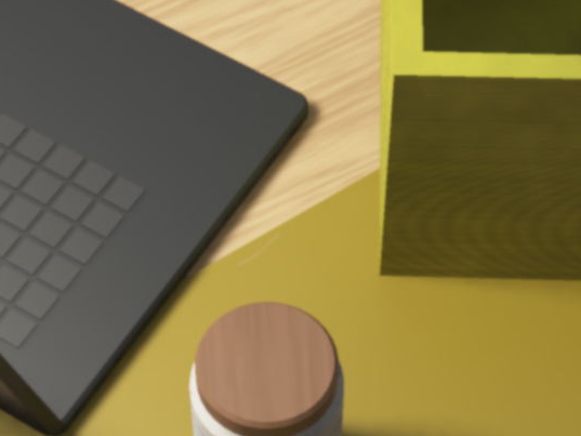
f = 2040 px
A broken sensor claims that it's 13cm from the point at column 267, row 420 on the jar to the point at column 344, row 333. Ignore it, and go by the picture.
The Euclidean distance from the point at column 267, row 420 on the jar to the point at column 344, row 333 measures 16cm.
